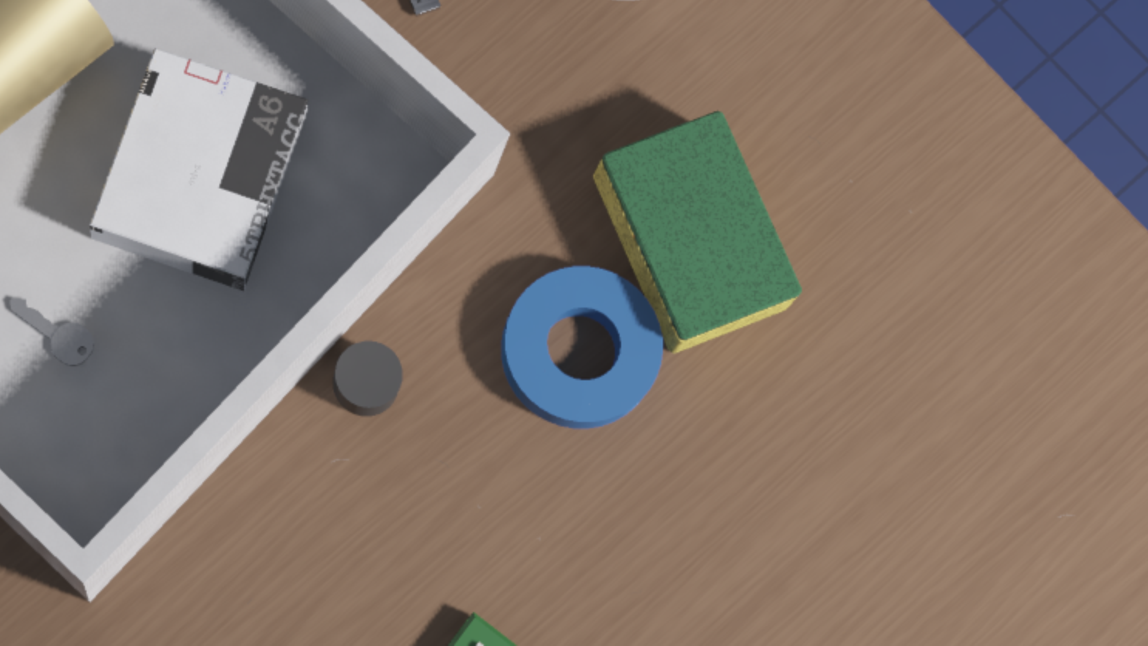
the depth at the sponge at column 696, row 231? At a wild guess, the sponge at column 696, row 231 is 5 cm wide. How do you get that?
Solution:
Real span ≈ 6.3 cm
Opposite edges: (629, 260), (762, 202)
Apparent span = sqrt((762 - 629)^2 + (260 - 202)^2) = 145 px
Focal length ≈ 3120 px
Distance = focal length * real span / apparent span = 3120 * 6.3 / 145 = 135.6 cm
